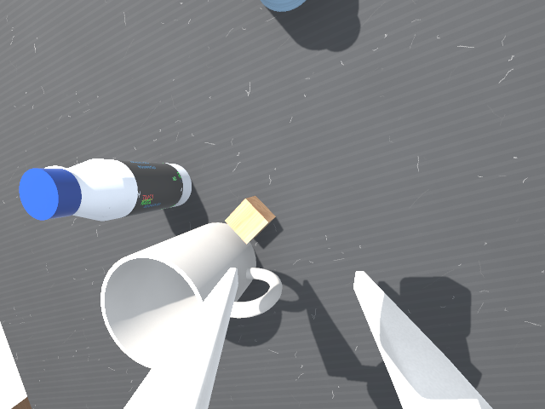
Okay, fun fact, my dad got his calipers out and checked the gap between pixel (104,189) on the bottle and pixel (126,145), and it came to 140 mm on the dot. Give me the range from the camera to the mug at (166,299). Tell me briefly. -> 238 mm from the camera.
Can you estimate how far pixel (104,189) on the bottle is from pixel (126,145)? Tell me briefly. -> 140 mm
